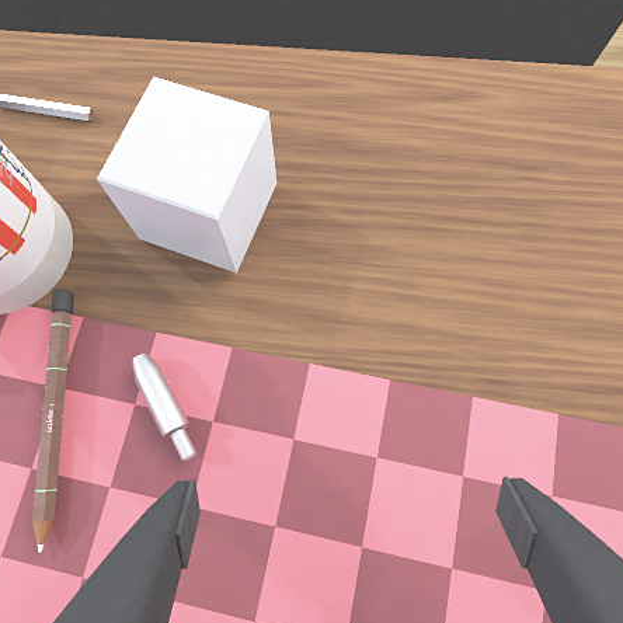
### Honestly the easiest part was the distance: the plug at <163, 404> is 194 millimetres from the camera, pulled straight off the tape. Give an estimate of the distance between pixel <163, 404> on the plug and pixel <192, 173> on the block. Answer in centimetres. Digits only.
9.1

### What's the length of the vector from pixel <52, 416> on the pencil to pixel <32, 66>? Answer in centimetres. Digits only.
19.4

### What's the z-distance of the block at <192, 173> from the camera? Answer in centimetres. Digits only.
18.5

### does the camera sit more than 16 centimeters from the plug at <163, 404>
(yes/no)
yes

